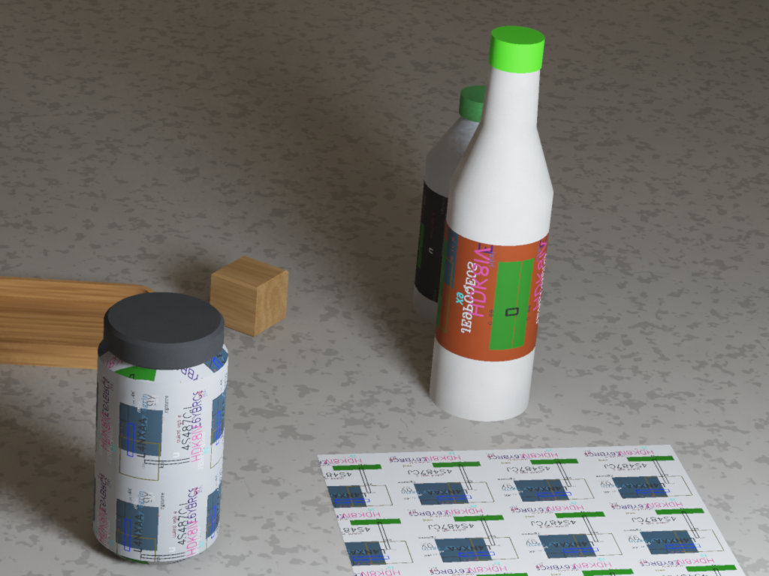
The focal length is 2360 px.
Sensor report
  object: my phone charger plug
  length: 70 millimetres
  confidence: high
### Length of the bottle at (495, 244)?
~236 millimetres.

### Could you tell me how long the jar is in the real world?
~141 millimetres.

